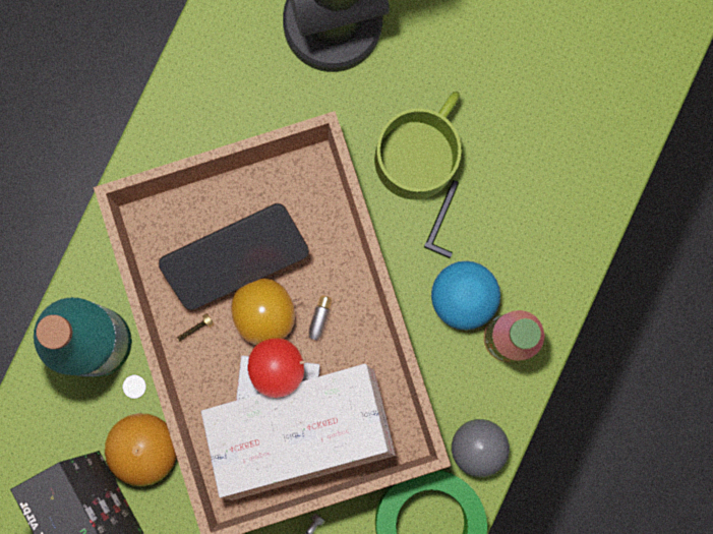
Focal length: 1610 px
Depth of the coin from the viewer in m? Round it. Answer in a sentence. The camera depth at the coin is 1.7 m.
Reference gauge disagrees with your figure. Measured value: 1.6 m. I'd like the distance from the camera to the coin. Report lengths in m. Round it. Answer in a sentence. In camera coordinates, the coin has a depth of 1.6 m.
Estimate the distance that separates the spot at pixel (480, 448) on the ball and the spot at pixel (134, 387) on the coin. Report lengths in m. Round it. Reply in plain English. Straight-line distance, the spot at pixel (480, 448) on the ball to the spot at pixel (134, 387) on the coin: 0.3 m.
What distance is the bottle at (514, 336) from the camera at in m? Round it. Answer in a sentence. The distance from the camera to the bottle at (514, 336) is 1.5 m.
